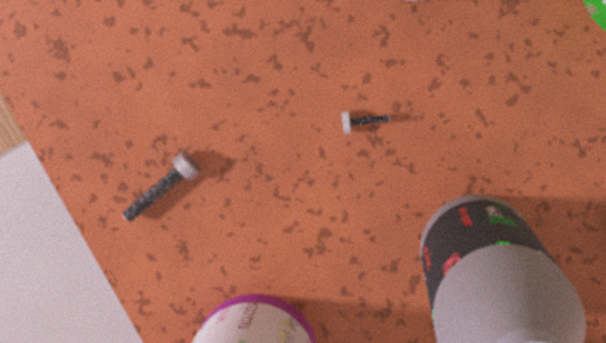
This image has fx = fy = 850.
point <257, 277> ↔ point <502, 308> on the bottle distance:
184 mm
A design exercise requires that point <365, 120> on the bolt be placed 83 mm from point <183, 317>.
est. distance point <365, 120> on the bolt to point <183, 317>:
150 mm
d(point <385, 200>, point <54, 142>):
182 mm
